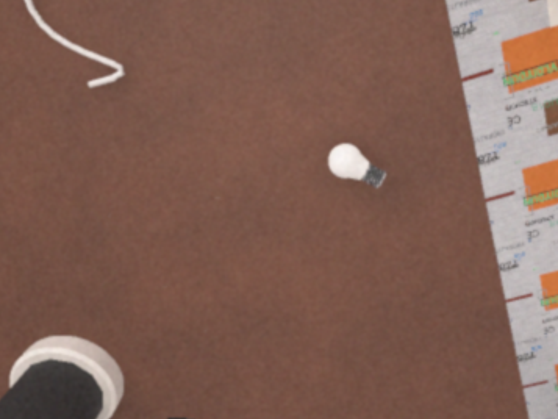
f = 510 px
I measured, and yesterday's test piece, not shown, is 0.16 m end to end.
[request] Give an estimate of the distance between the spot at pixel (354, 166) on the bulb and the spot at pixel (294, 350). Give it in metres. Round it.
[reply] 0.17
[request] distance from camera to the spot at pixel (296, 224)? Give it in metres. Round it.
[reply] 0.39
